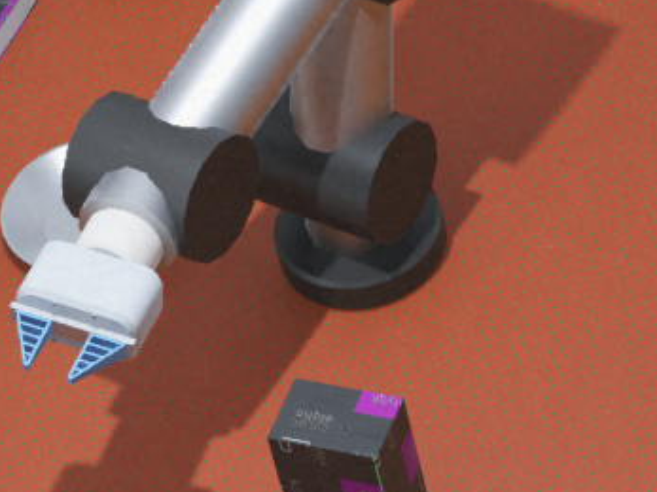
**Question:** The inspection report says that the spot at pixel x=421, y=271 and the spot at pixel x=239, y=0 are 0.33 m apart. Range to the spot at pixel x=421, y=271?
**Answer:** 4.6 m

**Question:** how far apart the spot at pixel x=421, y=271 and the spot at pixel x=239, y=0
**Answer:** 0.33 m

